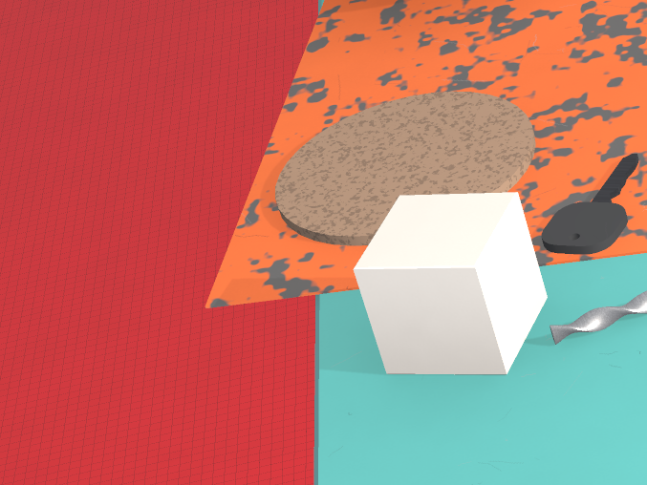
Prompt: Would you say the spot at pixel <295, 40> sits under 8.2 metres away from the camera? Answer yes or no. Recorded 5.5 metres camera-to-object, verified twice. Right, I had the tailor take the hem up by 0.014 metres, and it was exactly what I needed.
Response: Yes.

